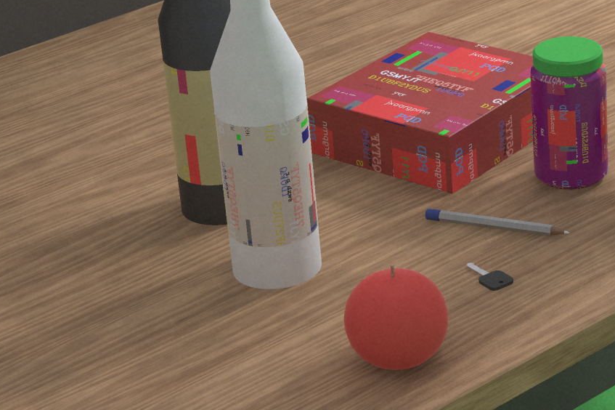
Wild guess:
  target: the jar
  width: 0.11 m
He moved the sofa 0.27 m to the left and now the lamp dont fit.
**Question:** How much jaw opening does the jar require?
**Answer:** 0.07 m

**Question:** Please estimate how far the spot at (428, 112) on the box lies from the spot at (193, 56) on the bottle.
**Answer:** 0.24 m

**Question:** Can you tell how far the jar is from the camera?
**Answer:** 1.77 m

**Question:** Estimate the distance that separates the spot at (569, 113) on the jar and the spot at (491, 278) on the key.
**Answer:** 0.19 m

